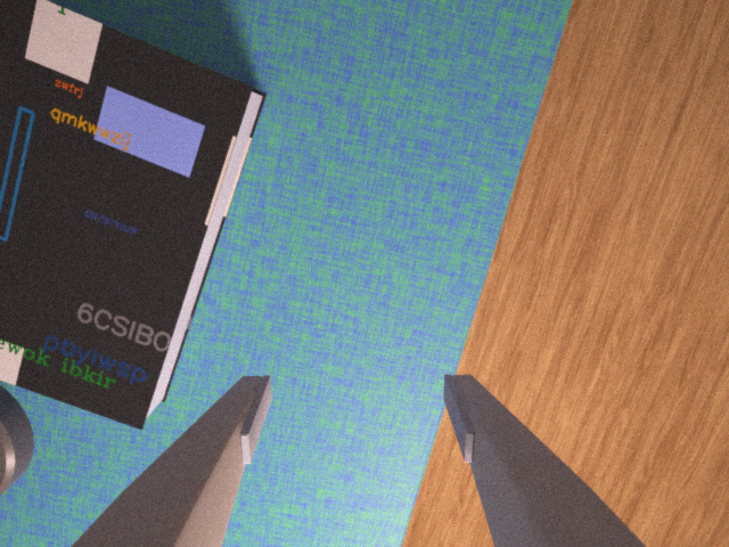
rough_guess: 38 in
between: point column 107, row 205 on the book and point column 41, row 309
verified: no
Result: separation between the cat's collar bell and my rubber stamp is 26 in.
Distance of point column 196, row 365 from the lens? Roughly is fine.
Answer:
12 in
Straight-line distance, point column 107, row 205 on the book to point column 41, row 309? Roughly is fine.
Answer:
3 in
